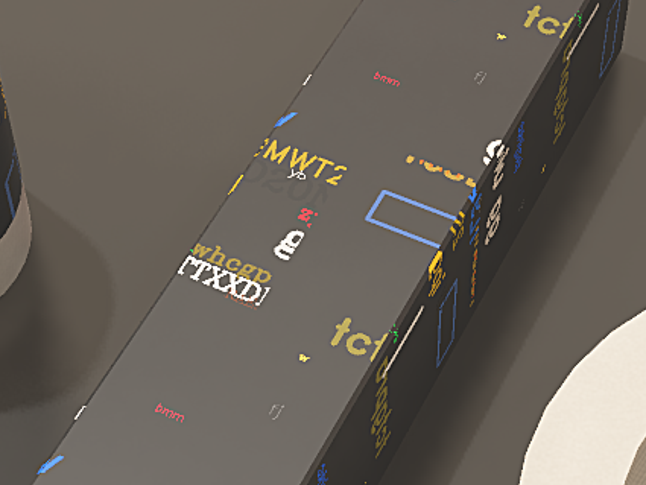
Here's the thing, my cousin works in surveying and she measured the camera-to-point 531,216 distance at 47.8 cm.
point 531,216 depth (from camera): 47.8 cm.
